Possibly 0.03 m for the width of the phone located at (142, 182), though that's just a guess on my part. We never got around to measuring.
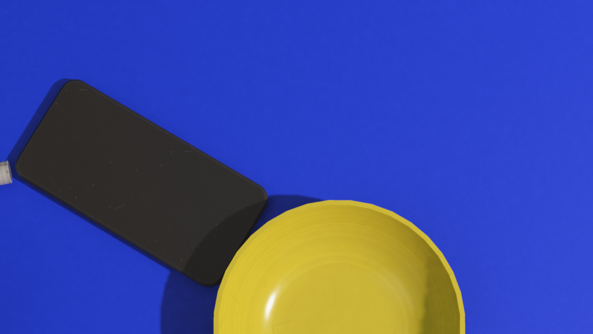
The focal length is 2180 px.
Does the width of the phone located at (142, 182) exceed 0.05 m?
Yep.
